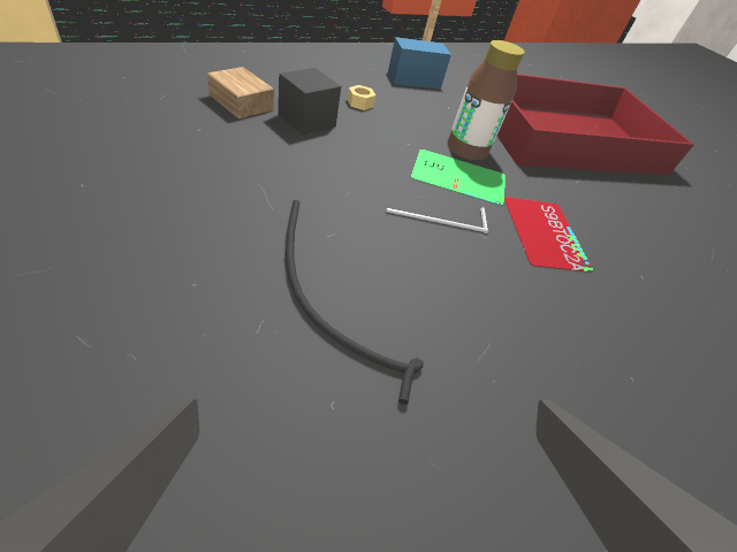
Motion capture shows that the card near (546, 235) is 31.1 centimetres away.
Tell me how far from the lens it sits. I'll go with the given 31.1 centimetres.
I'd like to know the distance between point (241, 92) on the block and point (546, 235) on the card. 25.8 centimetres
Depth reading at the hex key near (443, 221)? Depth: 29.7 centimetres.
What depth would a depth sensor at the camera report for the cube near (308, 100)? 32.4 centimetres from the camera.
